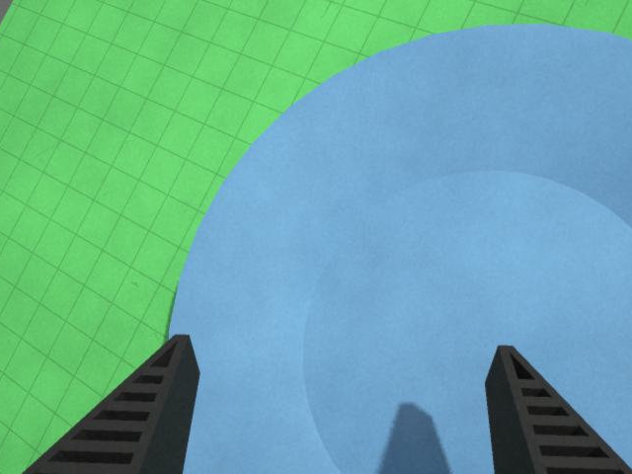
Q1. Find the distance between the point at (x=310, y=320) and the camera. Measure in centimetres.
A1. 17.9 centimetres

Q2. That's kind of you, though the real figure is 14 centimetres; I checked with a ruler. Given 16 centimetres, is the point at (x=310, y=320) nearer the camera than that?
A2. yep

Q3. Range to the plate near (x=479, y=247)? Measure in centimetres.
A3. 12.9 centimetres

